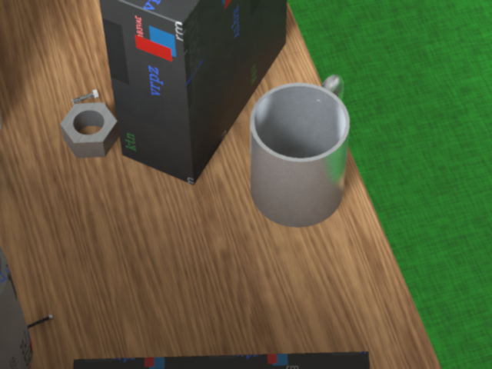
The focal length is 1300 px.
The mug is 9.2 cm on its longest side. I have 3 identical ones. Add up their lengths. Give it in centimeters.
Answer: It works out to 27.6 cm.
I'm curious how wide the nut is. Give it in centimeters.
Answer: 3.6 cm wide.
